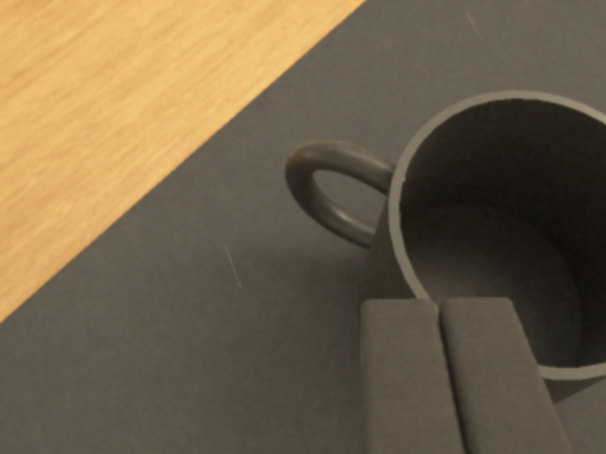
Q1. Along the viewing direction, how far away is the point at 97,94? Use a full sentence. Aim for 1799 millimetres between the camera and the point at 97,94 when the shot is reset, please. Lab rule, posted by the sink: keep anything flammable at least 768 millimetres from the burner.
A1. The point at 97,94 has a depth from the camera of 1347 millimetres.

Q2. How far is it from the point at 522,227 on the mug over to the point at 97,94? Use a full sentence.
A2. Between the point at 522,227 on the mug and the point at 97,94, the distance is 1188 millimetres.

